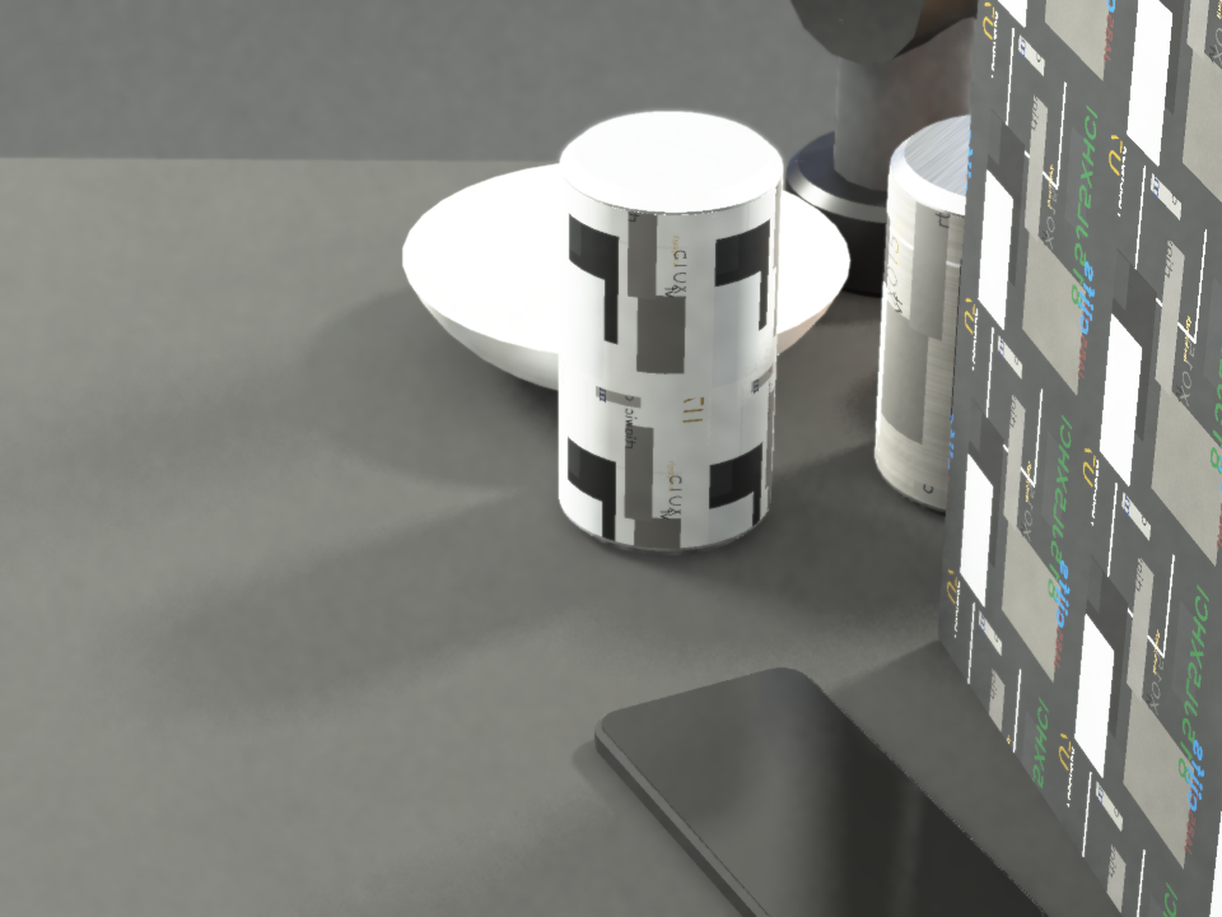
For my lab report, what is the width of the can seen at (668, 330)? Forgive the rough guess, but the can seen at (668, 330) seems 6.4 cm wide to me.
about 6.5 cm
